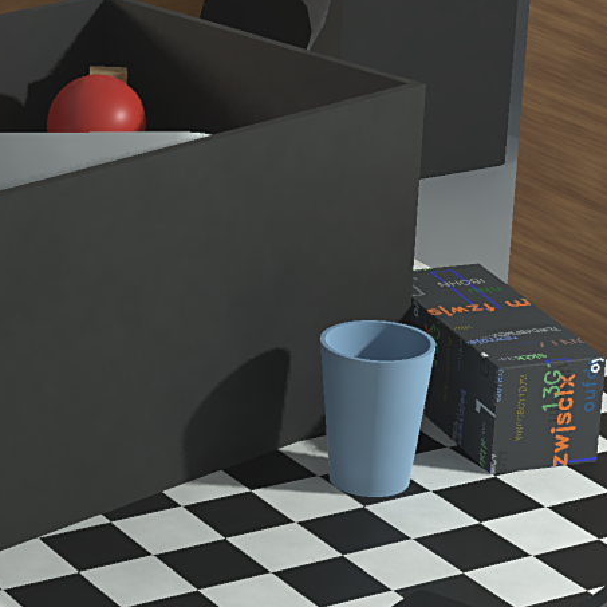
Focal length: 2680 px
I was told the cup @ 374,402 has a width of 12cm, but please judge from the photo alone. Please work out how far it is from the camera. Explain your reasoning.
Physical size: about 5.9 cm
Endpoints: (324, 408), (422, 408)
Apparent size = 422 - 324 = 98 px
Distance from the camera = focal length * physical size / apparent size = 2680 * 5.9 / 98 = 161.3 cm
